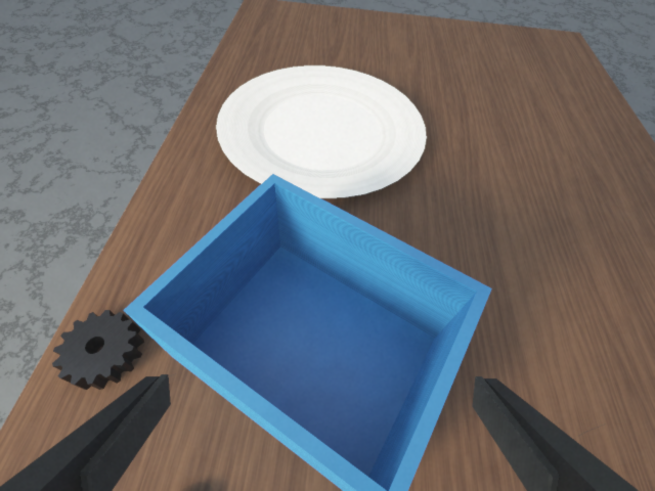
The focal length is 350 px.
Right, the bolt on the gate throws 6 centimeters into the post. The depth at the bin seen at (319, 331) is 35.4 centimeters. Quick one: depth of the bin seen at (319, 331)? 35.4 centimeters
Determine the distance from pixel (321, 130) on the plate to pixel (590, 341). 43.6 centimeters
